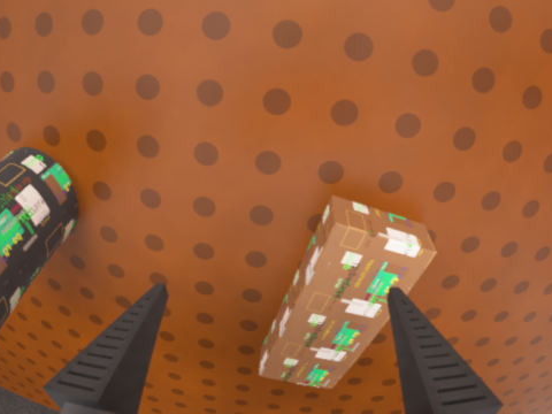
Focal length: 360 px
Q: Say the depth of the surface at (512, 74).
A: Roughly 0.145 m
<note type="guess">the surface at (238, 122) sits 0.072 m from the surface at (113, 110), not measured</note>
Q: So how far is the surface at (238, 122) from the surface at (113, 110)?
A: Roughly 0.069 m
